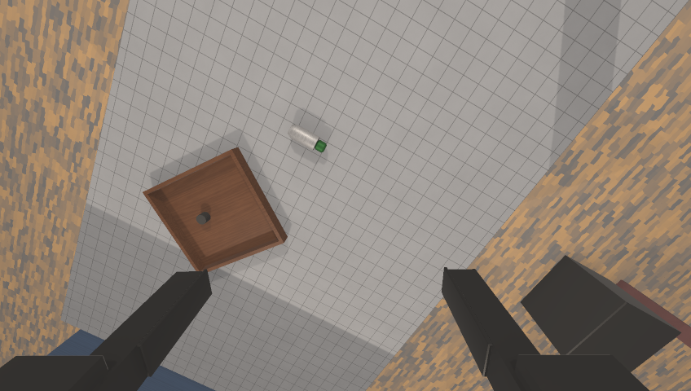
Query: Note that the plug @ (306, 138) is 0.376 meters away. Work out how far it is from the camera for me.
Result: 0.376 meters.
